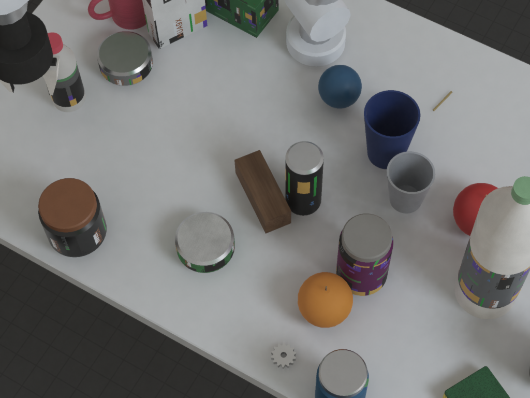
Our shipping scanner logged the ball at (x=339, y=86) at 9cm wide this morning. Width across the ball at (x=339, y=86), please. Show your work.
Actual size ≈ 9.0 cm (given)
No estimate is needed, so the answer is 9.0 cm.
